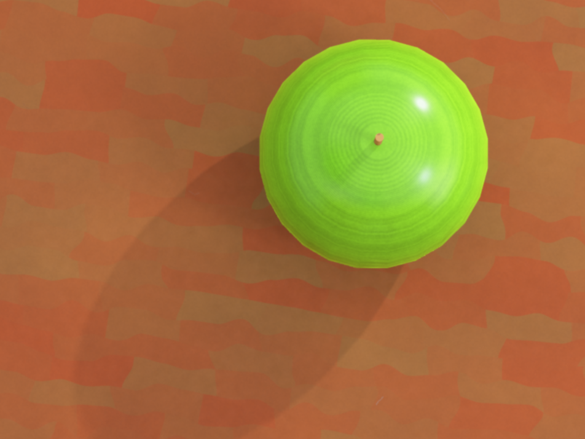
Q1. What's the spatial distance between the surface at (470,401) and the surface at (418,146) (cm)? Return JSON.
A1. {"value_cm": 10.4}

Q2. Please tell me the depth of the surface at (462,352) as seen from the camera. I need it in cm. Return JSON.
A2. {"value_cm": 68.9}

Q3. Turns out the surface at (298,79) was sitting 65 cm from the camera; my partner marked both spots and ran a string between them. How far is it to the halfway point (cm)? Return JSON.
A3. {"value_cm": 32.5}

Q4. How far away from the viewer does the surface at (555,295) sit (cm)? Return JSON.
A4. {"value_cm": 69.6}

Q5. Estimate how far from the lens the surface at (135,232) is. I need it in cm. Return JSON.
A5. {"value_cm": 69.6}

